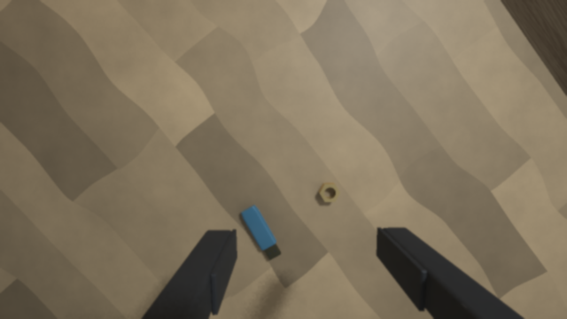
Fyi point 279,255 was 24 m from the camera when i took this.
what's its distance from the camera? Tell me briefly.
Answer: 24 m can't be right. It looks like about 24.1 cm.
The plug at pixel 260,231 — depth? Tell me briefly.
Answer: I'd estimate 23 cm.
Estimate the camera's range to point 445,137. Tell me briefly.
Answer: Somewhere near 23.3 cm.
